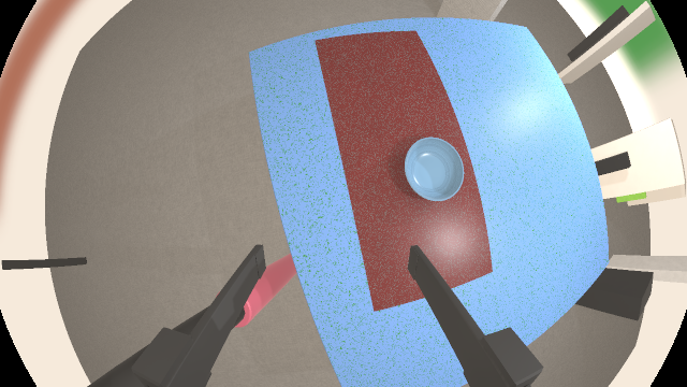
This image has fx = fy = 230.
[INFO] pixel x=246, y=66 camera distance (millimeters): 1241
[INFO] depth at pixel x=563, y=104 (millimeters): 475
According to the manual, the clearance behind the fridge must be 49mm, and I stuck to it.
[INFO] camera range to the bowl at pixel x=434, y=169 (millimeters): 440
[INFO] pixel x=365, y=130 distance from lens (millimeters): 455
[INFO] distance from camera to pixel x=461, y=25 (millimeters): 505
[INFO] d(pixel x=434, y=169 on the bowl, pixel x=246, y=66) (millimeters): 1405
